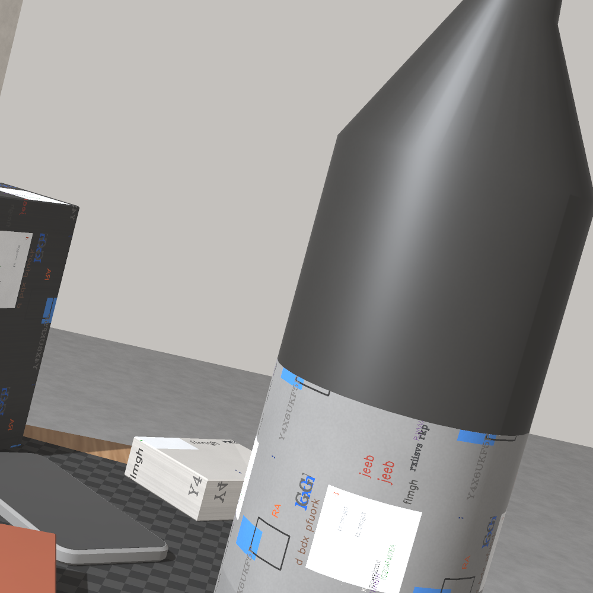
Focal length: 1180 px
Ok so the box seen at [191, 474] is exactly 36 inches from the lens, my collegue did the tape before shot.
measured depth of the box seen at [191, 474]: 36 inches
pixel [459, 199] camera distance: 17.7 inches
